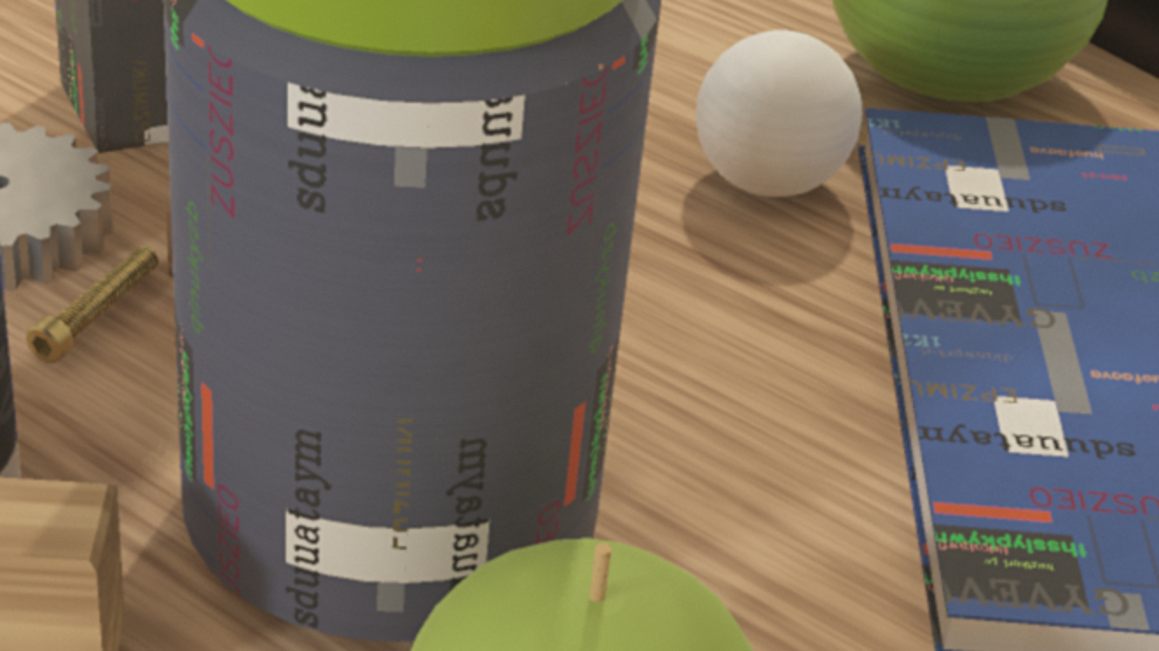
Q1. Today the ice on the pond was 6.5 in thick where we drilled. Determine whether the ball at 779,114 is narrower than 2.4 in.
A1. yes

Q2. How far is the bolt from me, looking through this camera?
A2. roughly 18.7 in

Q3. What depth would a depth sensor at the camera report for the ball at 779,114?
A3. roughly 20 in

